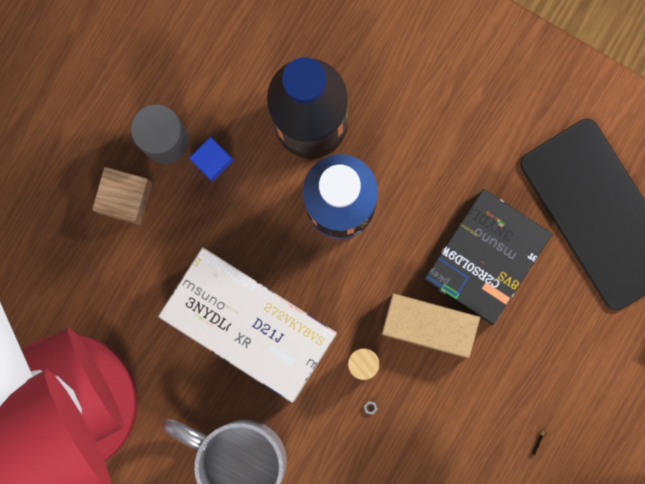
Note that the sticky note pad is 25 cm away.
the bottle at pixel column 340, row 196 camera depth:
132 cm
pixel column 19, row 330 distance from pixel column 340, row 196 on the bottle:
32 cm
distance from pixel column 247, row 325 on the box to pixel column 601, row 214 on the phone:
31 cm
